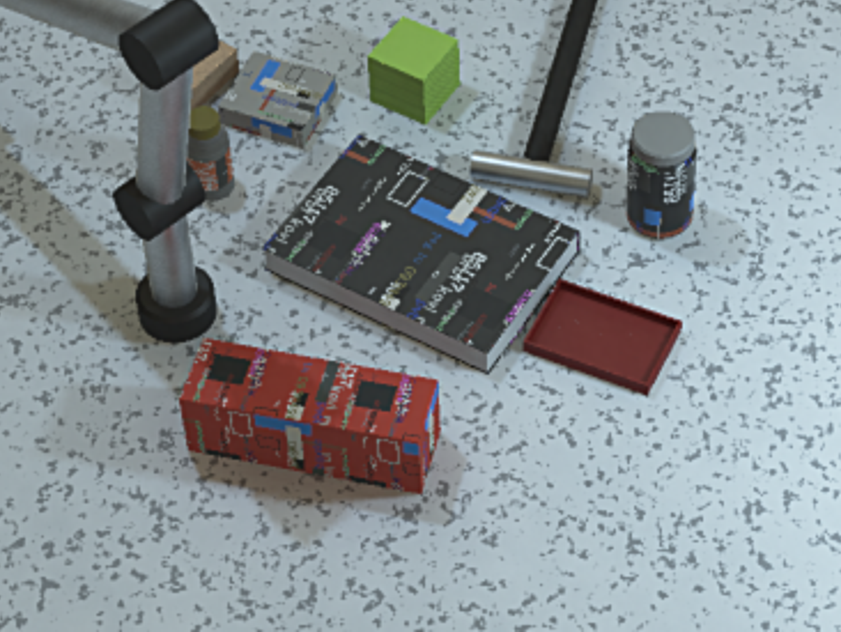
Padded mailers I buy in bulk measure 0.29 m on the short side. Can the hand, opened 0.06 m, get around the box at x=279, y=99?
Nope
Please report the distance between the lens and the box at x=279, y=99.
Roughly 2.46 m from the viewpoint.
